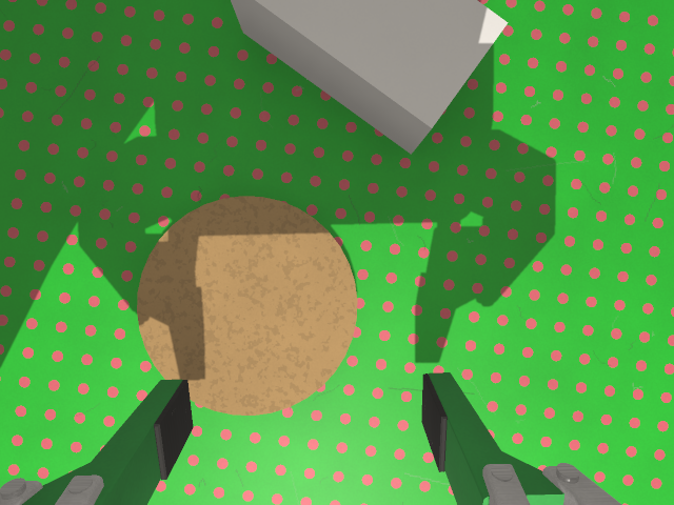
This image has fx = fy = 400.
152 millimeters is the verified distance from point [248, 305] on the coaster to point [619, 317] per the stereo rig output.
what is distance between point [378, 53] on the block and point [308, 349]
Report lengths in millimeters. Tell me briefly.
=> Straight line: 110 mm.
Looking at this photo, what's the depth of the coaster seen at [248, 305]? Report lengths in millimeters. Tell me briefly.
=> That's 161 mm.
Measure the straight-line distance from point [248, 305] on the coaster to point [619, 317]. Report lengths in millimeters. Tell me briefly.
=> 152 mm
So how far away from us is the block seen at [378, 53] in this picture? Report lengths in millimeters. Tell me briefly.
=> The depth is 131 mm.
